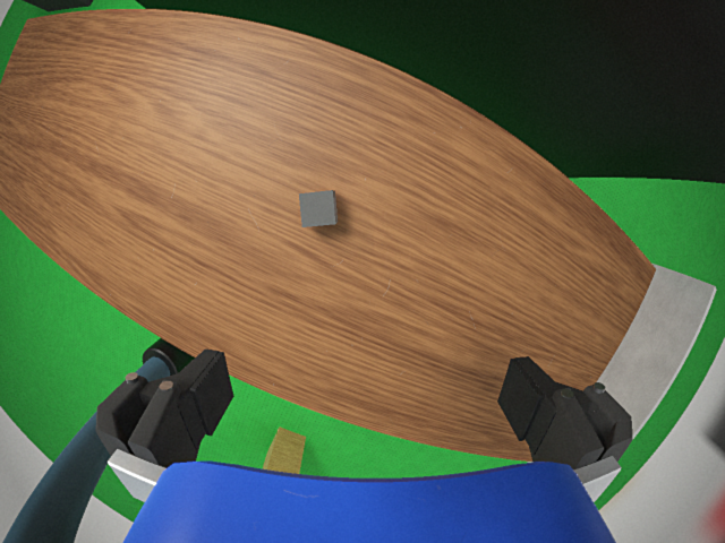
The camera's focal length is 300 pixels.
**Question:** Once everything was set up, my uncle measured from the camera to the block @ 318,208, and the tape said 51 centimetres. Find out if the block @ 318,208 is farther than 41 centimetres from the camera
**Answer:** yes

